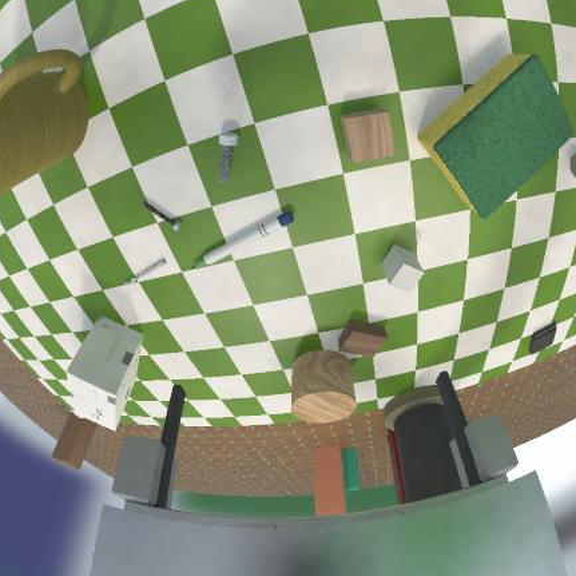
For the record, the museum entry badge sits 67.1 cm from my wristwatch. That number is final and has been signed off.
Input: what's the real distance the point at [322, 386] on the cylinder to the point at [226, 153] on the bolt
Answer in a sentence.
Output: A straight line from the point at [322, 386] on the cylinder to the point at [226, 153] on the bolt would be 19.8 cm long.
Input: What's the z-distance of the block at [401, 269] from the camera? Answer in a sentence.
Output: Along the camera's viewing axis, the block at [401, 269] is 19.9 cm out.
